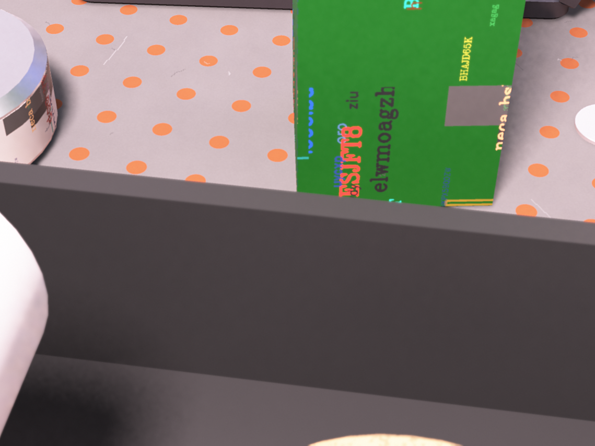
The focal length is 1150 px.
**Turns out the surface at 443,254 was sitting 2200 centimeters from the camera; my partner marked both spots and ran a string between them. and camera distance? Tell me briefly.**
About 30.3 centimeters, going by the photo. Is 2200 centimeters a typo?

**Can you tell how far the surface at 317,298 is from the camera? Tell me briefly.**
It's roughly 32.2 centimeters from the lens.

